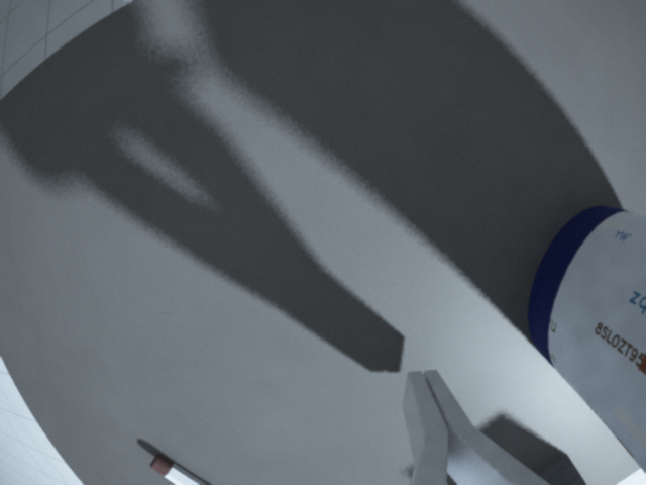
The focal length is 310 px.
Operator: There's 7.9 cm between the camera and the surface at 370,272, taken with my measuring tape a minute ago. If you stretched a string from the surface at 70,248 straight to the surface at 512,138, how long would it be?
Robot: I get 14.1 cm.
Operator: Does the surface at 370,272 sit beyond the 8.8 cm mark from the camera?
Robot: No
